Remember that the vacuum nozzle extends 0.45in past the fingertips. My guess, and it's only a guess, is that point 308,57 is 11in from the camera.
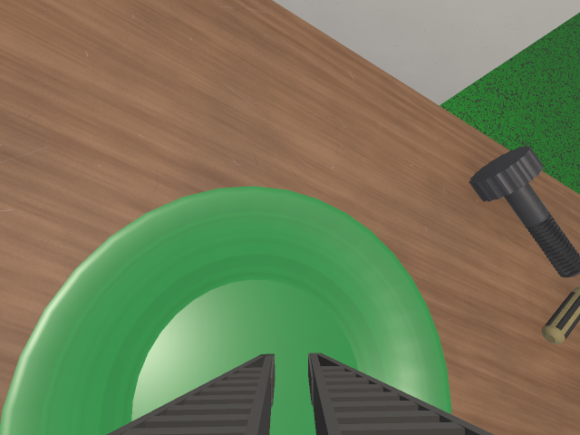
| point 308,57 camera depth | 9.2in |
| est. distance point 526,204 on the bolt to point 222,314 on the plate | 7.4in |
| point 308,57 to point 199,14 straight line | 2.5in |
